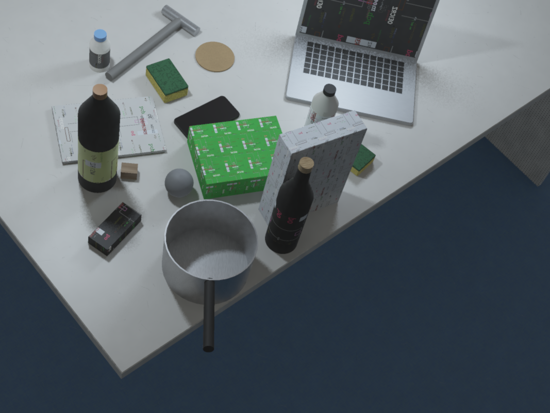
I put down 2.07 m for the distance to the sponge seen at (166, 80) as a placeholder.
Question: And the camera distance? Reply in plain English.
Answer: About 2.38 m from the camera.

